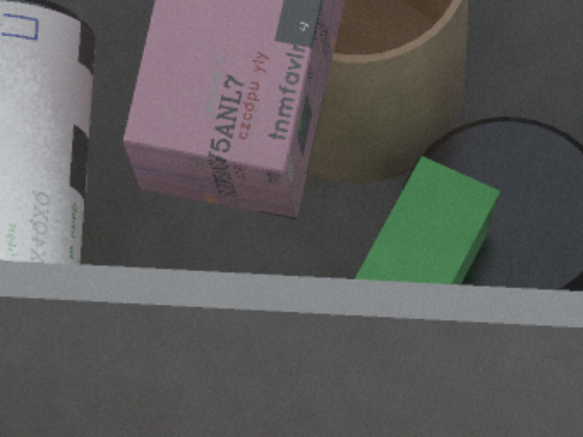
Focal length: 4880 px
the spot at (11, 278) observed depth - 170 cm
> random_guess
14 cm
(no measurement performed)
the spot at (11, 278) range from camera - 170 cm
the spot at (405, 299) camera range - 169 cm
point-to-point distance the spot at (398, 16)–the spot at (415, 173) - 12 cm
